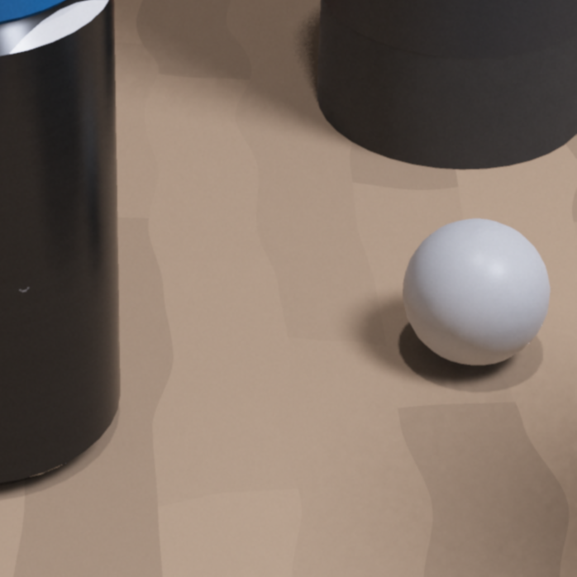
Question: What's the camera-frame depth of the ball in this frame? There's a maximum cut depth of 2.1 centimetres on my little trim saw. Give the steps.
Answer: Physical size ≈ 3.9 cm
Edge pixels: (402, 292), (549, 292)
Apparent size = 549 - 402 = 147 px
Focal length ≈ 2310 px
Depth = focal length * physical size / apparent size = 2310 * 3.9 / 147 = 61.3 cm
